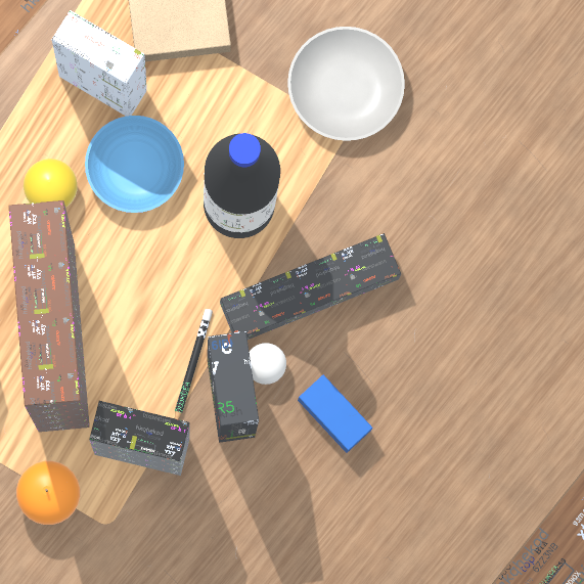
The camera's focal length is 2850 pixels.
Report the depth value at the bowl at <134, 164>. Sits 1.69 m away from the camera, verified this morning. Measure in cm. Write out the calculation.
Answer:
Depth = 169.0 cm (your figure)
There's nothing to calculate: the depth is 169.0 cm.
